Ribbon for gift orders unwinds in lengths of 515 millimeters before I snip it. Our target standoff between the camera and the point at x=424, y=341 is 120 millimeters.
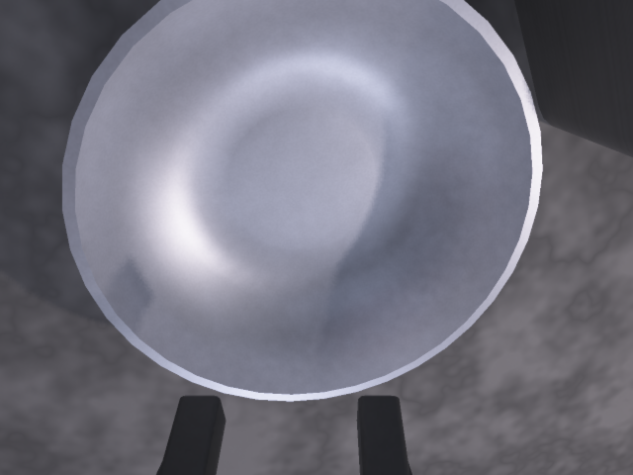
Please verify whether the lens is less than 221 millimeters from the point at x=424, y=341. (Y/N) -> Y
